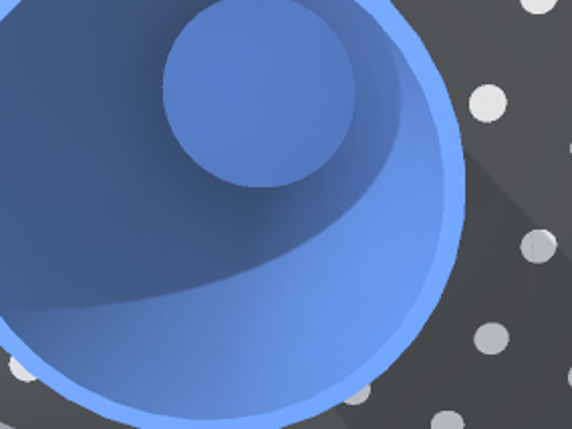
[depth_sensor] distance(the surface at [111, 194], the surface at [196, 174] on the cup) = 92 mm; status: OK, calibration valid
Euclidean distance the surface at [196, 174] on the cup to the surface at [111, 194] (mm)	92
